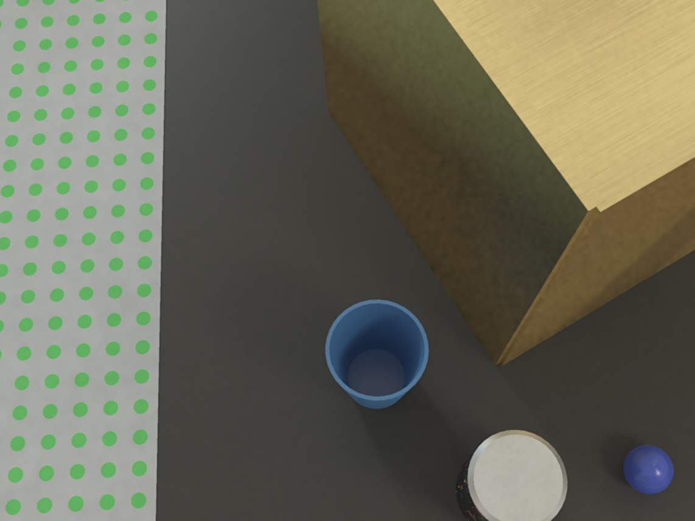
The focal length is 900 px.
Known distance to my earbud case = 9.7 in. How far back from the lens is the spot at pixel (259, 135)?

Approx. 34.9 in.

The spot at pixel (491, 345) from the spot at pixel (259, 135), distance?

Approx. 12.2 in.

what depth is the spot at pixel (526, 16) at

Approx. 19.5 in.

